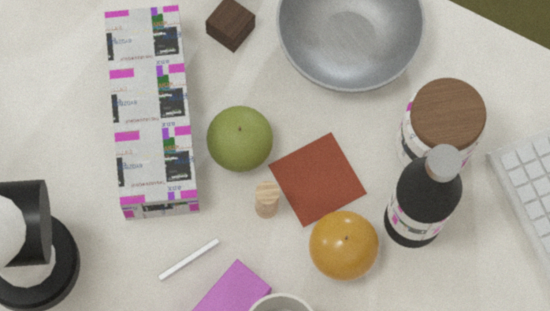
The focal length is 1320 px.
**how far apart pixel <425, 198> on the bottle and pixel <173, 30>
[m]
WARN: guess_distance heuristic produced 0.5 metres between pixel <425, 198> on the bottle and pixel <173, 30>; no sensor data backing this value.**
0.32

